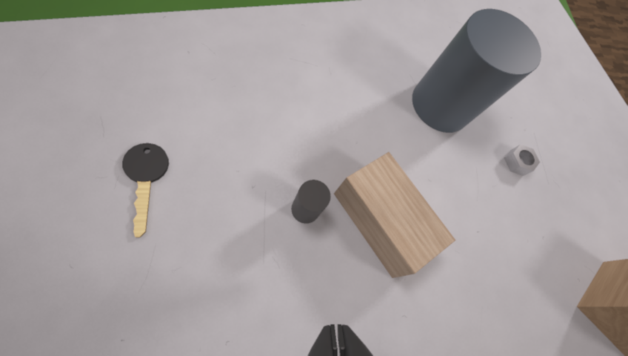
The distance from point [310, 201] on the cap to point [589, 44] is 221.7 cm.
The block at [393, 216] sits 18.8 cm from the camera.
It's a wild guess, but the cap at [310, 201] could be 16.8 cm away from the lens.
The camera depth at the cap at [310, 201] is 18.3 cm.
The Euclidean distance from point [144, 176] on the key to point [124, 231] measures 3.3 cm.
